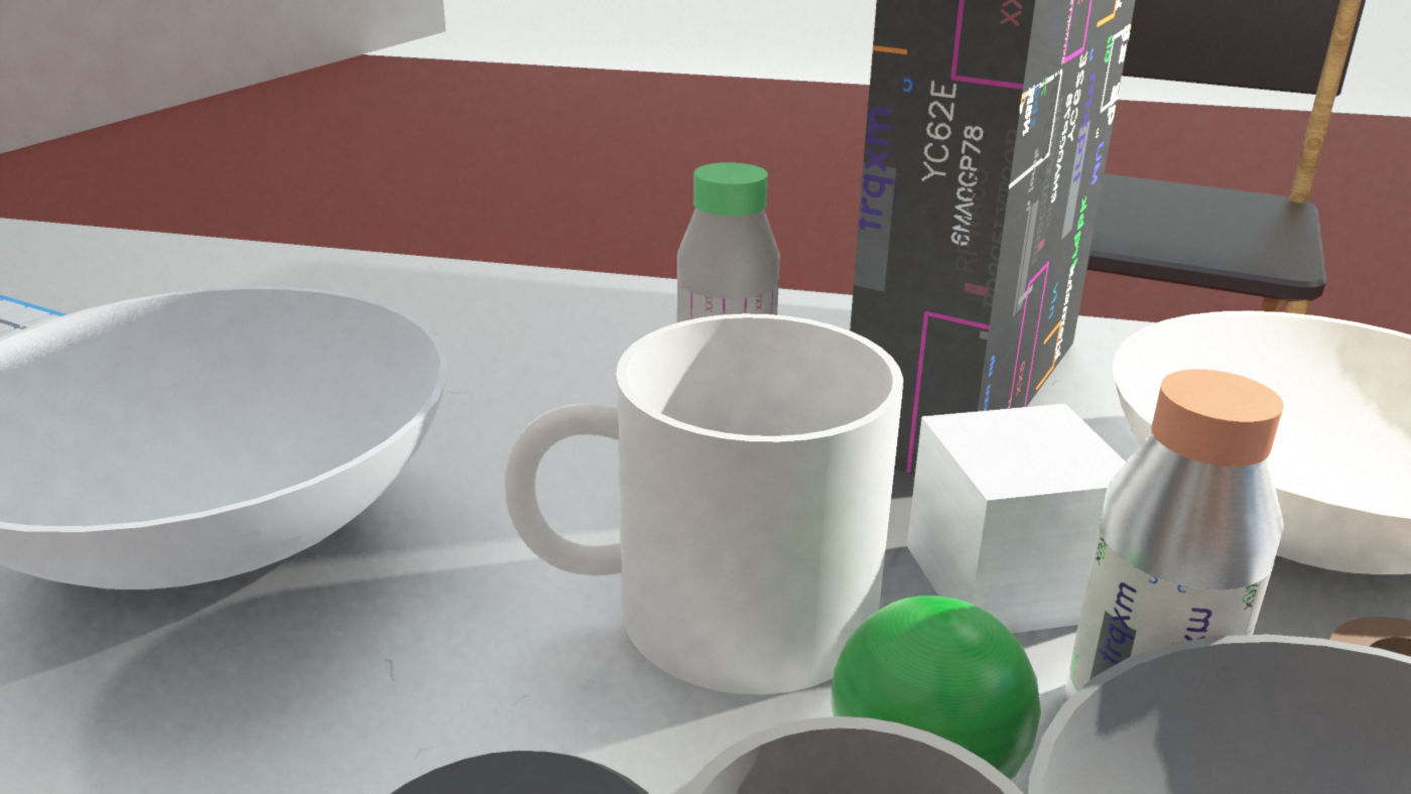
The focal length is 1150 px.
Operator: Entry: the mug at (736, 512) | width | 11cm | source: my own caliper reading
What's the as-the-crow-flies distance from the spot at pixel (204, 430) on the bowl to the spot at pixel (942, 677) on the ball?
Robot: 31cm
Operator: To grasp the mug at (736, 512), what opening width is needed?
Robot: 11cm
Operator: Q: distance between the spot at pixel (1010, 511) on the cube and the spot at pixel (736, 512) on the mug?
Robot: 8.6cm
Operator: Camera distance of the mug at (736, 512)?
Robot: 30.1cm
